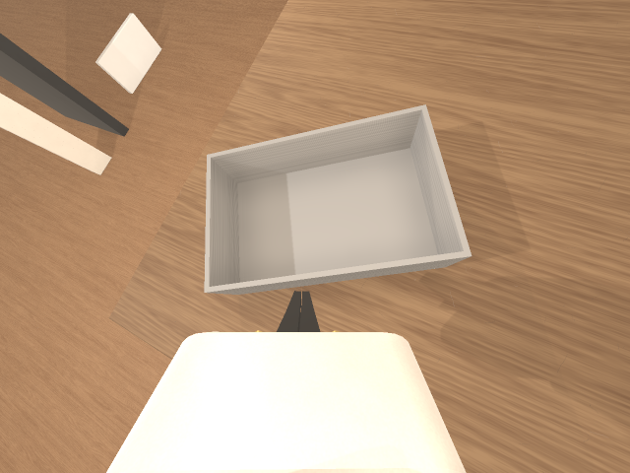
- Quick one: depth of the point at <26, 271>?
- Somewhere near 143.2 centimeters.
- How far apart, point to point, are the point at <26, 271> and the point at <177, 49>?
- Looks like 172.6 centimeters.
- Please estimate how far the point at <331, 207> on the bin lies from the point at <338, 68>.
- 19.9 centimeters
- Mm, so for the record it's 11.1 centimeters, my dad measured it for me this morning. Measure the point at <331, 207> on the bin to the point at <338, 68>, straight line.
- It's 11.1 centimeters, as stated.
